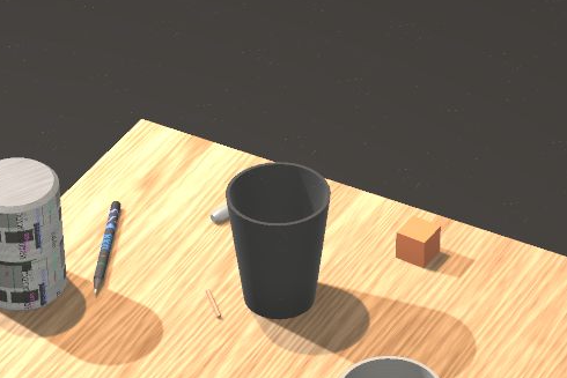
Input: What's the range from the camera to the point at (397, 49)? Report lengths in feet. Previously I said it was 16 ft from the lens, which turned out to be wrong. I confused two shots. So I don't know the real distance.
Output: About 12.2 ft.
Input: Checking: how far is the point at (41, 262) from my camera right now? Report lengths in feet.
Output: About 6.8 ft.
